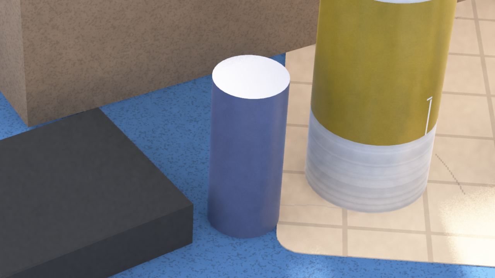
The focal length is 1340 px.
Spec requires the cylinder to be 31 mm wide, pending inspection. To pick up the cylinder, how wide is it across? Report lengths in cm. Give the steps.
Depth ~ 59.1 cm
Edges: (209, 145), (284, 148)
Size in pixels = sqrt((284 - 209)**2 + (148 - 145)**2) = 75 px
Physical size = depth * size in pixels / focal length = 59.1 * 75 / 1340 = 3.3 cm
